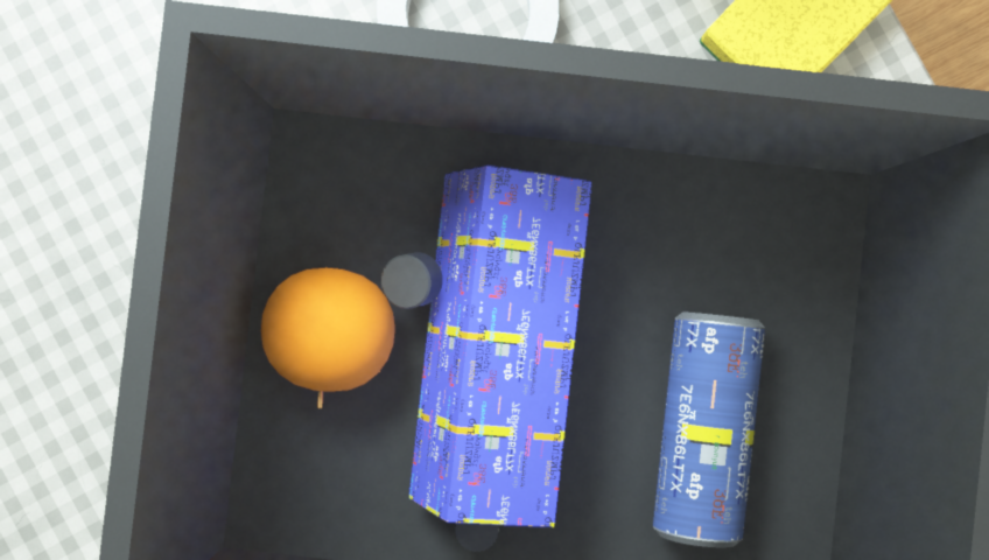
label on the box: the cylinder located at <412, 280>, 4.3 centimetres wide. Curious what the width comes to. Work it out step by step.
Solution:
Actual size = 4.3 cm (your figure)
Answer: 4.3 cm
